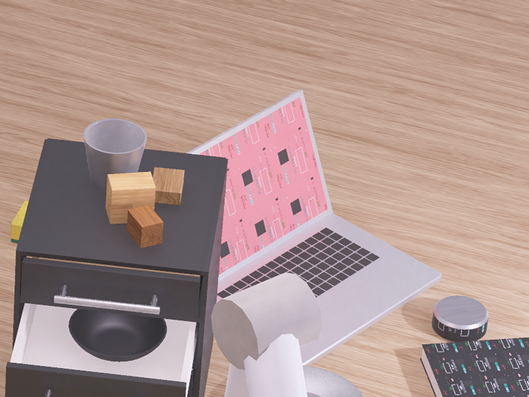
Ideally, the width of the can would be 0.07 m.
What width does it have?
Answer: 0.08 m
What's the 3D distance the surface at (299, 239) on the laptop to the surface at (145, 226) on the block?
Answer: 0.67 m
